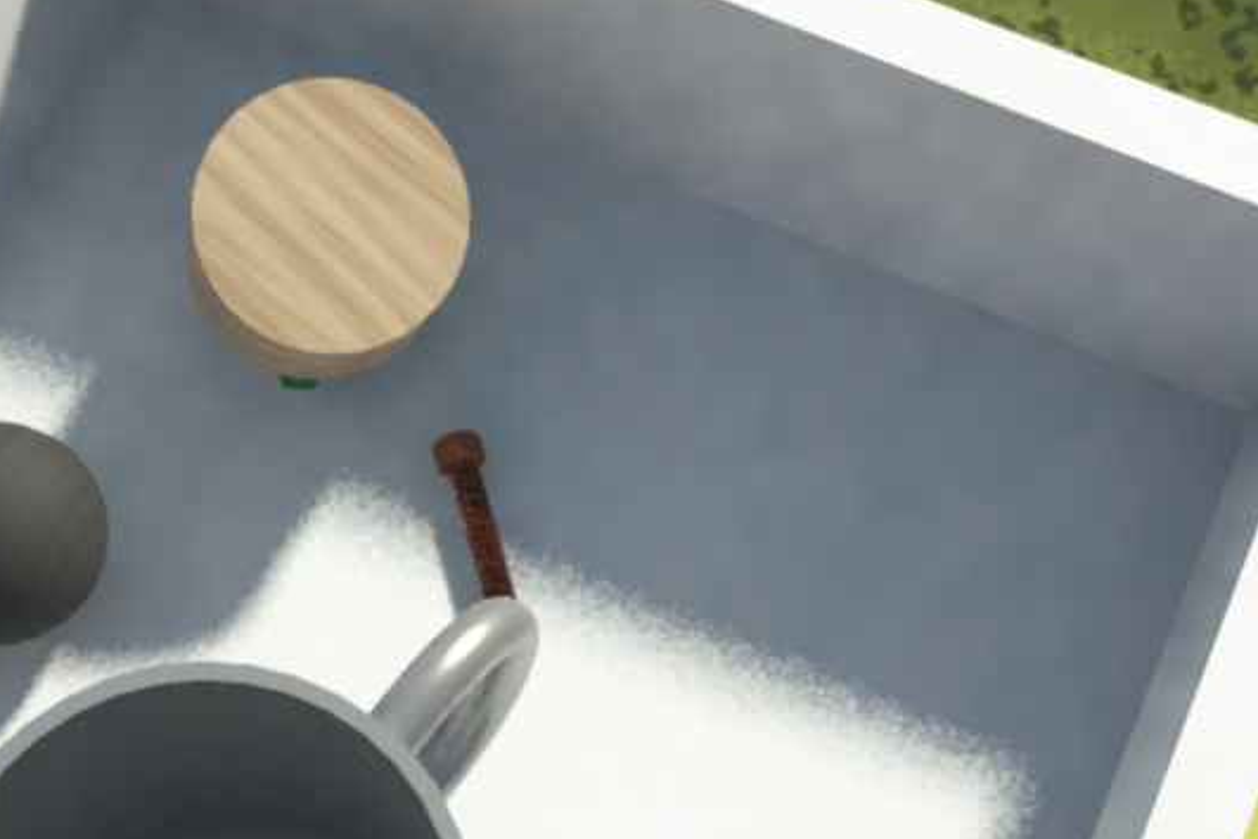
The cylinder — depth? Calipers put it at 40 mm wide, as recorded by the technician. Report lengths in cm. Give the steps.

True size ≈ 4.0 cm (given)
Edges: (188, 228), (467, 228)
Size in the image = 467 - 188 = 279 px
Focal length ≈ 2800 px
Distance from the camera = focal length · true size / size in the image = 2800 · 4.0 / 279 = 40.1 cm
